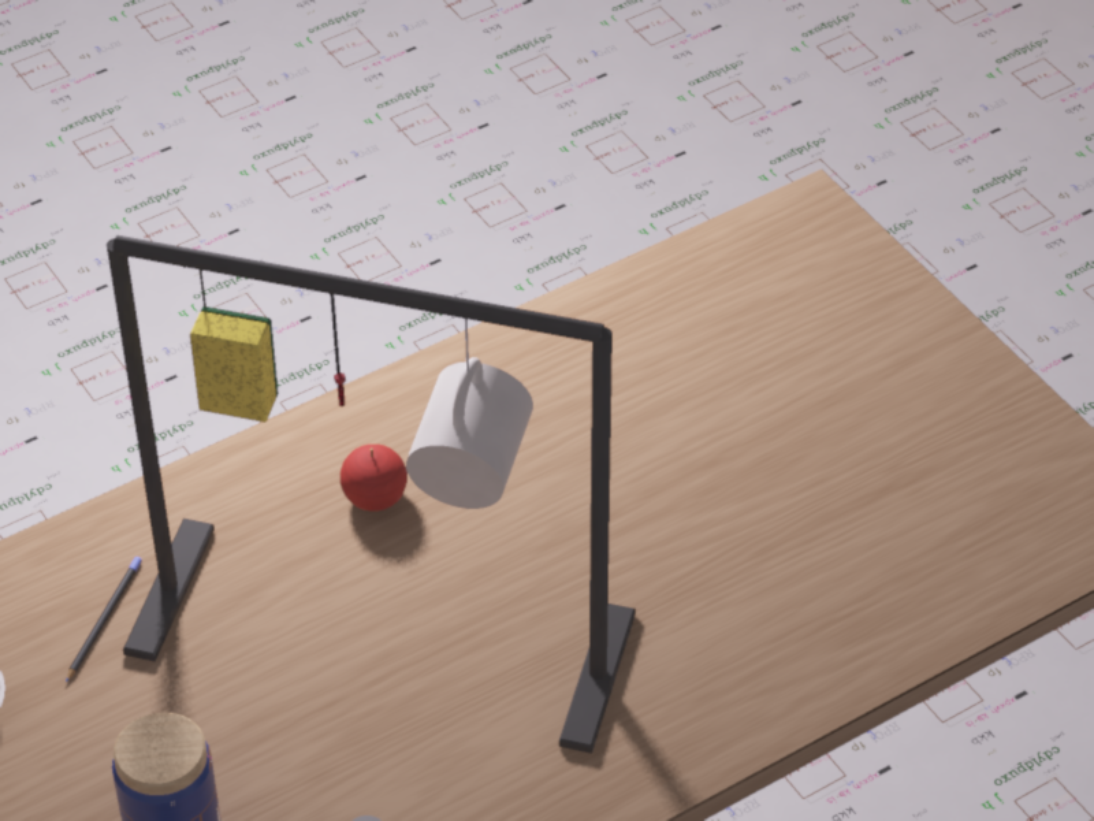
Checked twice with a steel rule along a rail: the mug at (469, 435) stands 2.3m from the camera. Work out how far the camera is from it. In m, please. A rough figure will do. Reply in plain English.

Seen from the camera, the mug at (469, 435) lies at a depth of 2.3m.

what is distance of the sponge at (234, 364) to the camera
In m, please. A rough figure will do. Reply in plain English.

Seen from the camera, the sponge at (234, 364) lies at a depth of 2.3m.

